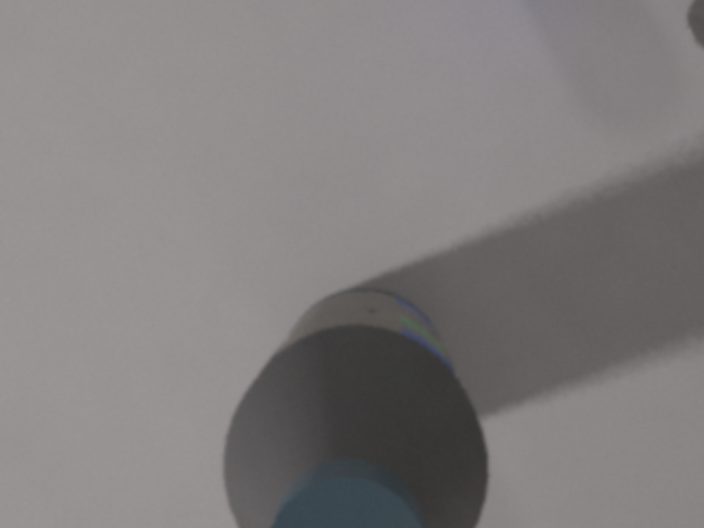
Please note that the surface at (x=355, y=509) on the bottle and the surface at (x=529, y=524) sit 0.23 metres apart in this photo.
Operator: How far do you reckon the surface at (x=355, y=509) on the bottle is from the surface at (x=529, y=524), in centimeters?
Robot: 23 centimeters
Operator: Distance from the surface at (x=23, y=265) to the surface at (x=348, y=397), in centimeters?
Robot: 22.1 centimeters
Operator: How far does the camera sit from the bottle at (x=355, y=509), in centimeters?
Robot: 18.3 centimeters
